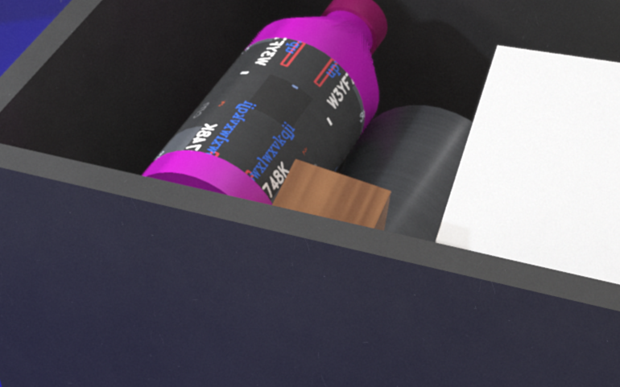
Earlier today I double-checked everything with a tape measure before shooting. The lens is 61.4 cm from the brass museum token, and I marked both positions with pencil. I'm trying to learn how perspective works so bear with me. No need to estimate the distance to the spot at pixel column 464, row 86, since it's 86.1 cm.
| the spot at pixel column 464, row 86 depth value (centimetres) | 86.1 |
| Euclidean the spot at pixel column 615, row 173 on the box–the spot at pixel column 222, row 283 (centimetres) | 16.4 |
